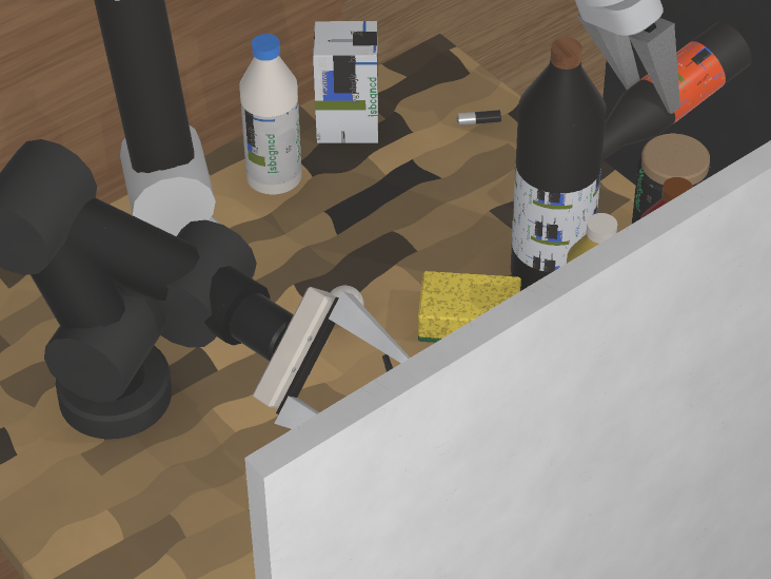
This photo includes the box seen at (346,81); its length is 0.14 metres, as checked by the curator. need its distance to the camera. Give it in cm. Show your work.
True size = 14.0 cm, as given
Endpoints: (345, 21), (345, 142)
Apparent size = 142 − 21 = 121 px
Focal length ≈ 1990 px
Depth = focal length × true size / apparent size = 1990 × 14.0 / 121 = 230.2 cm
